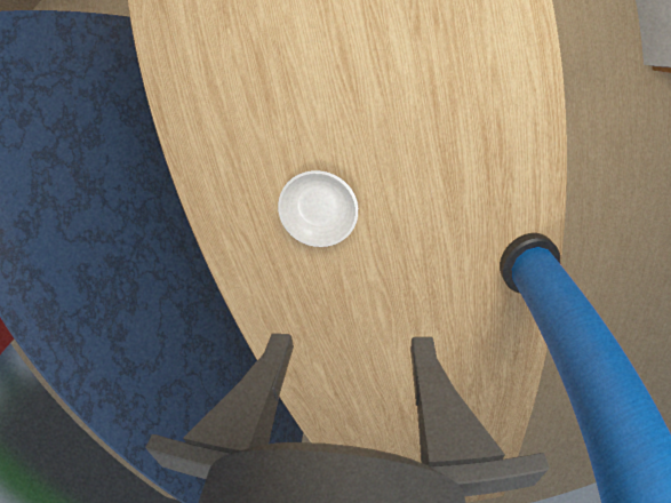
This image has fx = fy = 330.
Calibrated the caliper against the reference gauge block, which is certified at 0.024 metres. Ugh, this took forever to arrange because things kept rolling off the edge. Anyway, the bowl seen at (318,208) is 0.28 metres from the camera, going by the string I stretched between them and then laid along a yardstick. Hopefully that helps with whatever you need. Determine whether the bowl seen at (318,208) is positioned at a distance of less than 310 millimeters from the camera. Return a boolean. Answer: True
